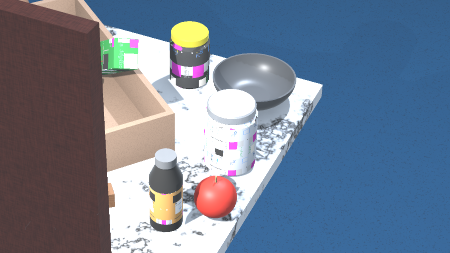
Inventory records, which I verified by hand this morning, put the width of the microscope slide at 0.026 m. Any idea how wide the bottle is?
~0.05 m
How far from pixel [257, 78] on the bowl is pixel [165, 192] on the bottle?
~0.4 m
